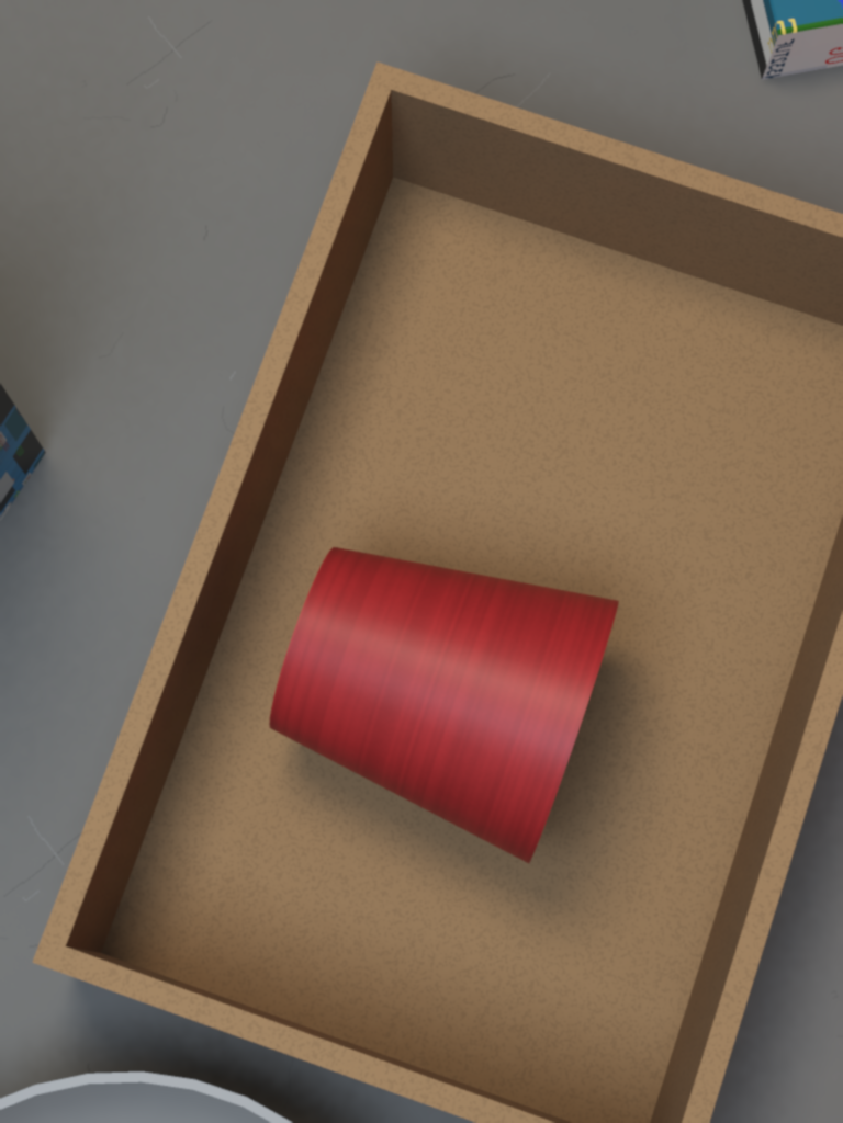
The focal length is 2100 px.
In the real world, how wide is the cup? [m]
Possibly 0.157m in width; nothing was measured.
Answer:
Approx. 0.09m.
